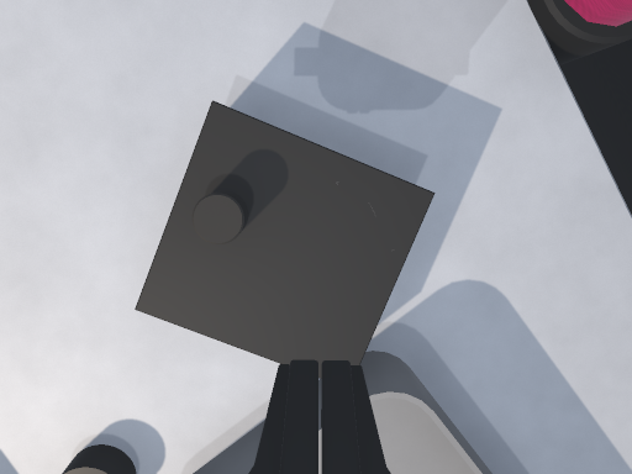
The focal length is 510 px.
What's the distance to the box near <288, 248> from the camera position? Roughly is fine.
11 in
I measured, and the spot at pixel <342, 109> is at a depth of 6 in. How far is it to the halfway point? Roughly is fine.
3 in
